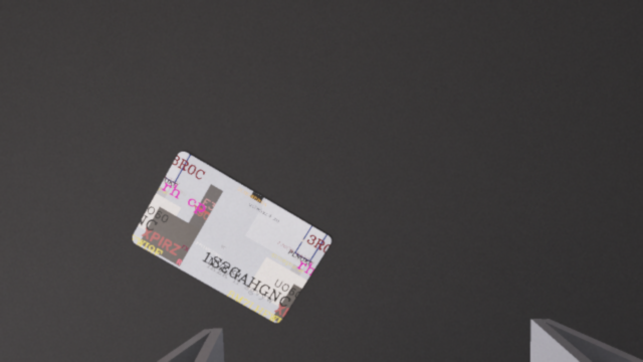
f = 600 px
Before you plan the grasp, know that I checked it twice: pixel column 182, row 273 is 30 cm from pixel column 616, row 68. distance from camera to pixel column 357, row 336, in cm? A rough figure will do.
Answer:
40 cm
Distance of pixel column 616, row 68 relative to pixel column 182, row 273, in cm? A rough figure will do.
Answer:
30 cm
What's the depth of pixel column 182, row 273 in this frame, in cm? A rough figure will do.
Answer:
39 cm
